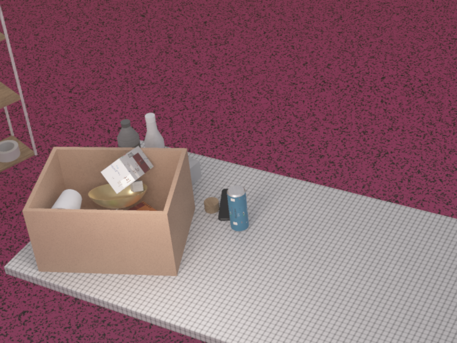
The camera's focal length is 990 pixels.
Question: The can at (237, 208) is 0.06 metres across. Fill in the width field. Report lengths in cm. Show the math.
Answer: Real span = 6.0 cm (from the question)
There's nothing to calculate: the width is 6.0 cm.
